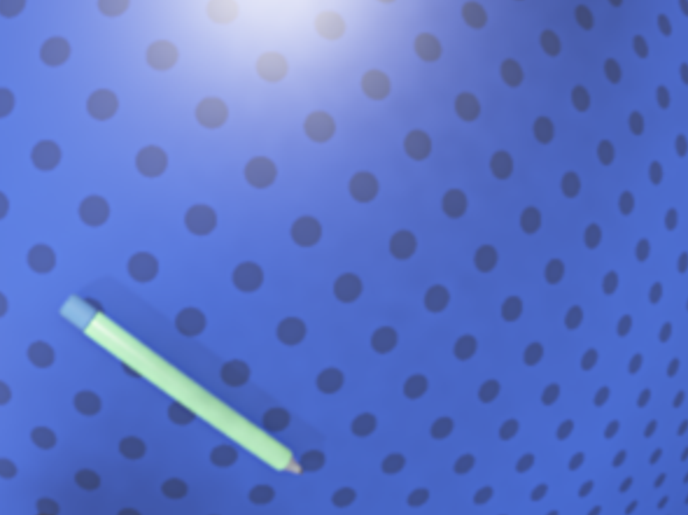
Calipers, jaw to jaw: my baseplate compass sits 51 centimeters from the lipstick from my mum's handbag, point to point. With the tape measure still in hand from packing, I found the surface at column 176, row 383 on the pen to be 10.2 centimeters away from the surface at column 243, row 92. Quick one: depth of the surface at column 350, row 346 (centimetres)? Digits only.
19.1
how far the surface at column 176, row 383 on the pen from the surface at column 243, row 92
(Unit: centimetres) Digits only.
10.2
